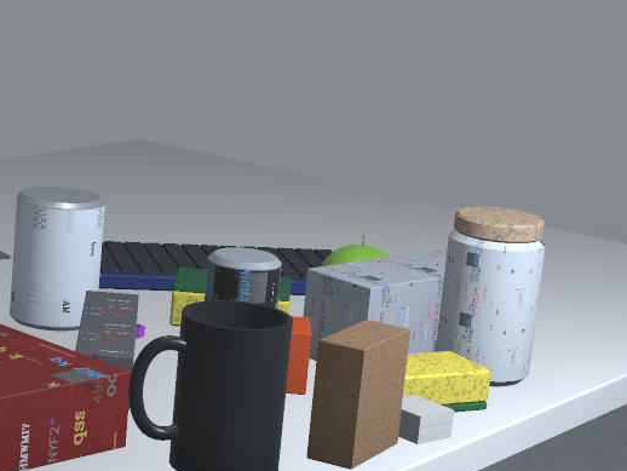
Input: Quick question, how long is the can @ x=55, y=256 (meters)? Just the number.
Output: 0.12
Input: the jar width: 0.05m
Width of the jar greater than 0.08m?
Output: no
